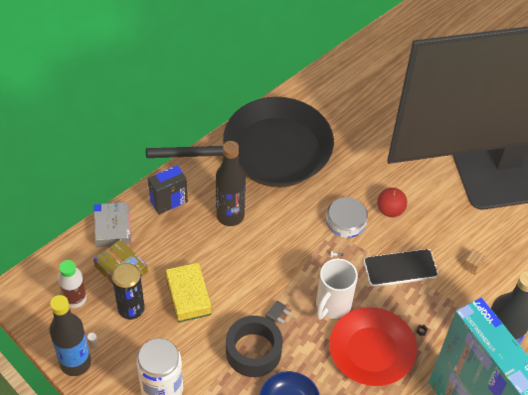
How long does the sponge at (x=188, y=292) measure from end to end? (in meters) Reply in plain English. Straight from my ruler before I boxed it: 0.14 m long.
The longest visible dimension of the sponge at (x=188, y=292) is 0.14 m.

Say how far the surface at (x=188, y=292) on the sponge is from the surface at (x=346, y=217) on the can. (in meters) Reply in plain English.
Straight-line distance, the surface at (x=188, y=292) on the sponge to the surface at (x=346, y=217) on the can: 0.47 m.

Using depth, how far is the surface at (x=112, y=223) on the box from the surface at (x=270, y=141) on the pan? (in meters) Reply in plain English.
Straight-line distance, the surface at (x=112, y=223) on the box to the surface at (x=270, y=141) on the pan: 0.52 m.

